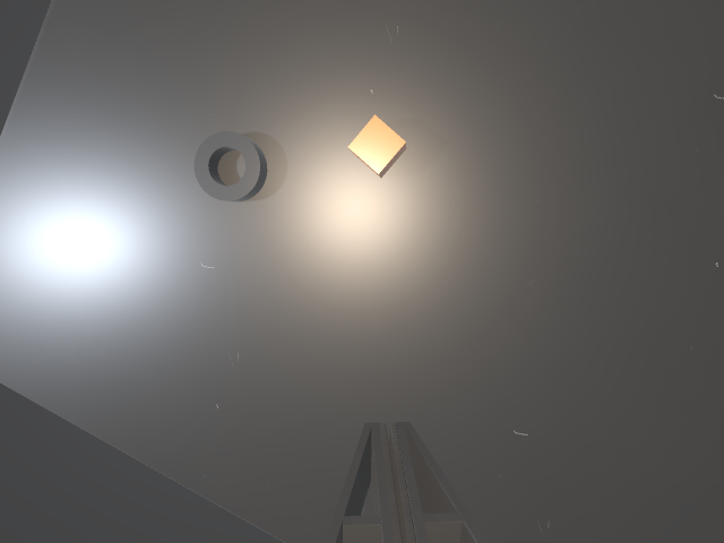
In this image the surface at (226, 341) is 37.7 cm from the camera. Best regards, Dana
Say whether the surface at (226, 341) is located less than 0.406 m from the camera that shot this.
yep
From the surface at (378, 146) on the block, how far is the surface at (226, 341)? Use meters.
0.195 m
